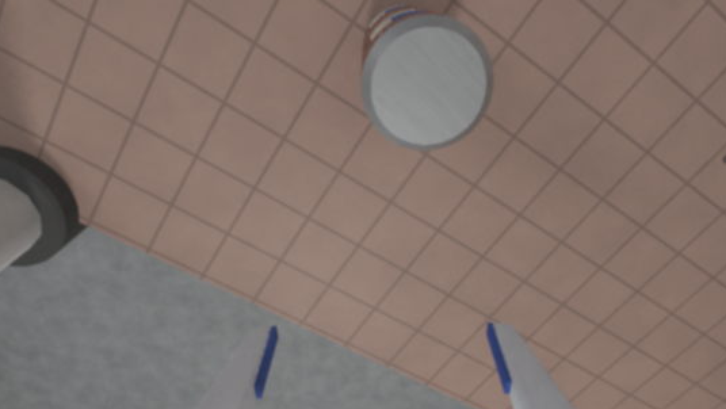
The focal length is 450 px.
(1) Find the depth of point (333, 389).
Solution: 163 cm
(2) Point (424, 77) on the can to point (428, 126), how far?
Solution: 1.9 cm
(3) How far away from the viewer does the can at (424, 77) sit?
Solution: 17.2 cm
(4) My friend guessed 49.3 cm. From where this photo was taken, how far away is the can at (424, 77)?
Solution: 17.2 cm
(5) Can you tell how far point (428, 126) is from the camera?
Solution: 18 cm
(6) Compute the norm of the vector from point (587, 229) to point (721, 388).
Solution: 25.4 cm
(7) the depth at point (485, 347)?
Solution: 40.5 cm
